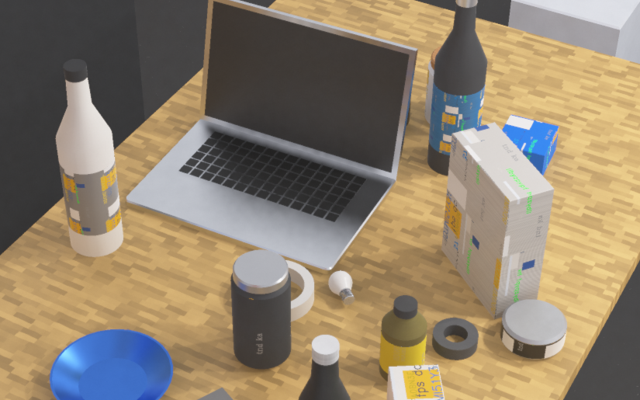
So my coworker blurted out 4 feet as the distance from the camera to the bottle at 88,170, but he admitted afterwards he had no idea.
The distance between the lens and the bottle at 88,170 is 6 feet.
